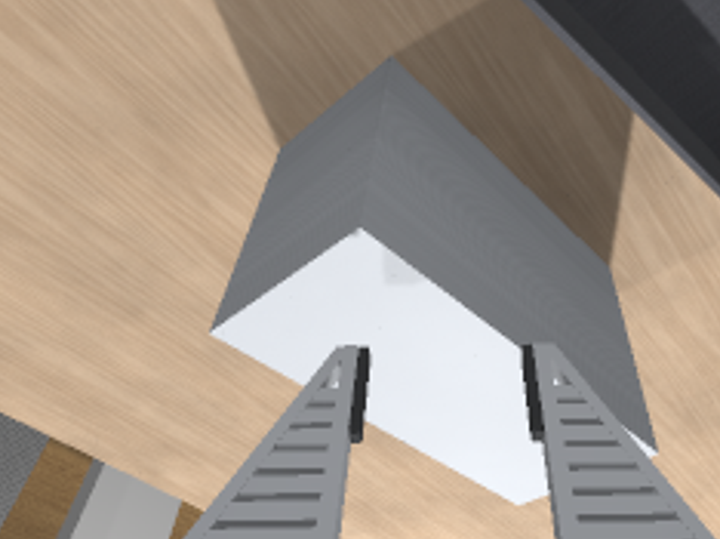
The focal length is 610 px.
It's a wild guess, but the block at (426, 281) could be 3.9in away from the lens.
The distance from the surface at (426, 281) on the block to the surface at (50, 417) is 11.9in.
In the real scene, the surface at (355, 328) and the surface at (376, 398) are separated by 1.3in, point to point.
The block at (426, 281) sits 5.7in from the camera.
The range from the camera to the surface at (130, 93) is 8.4in.
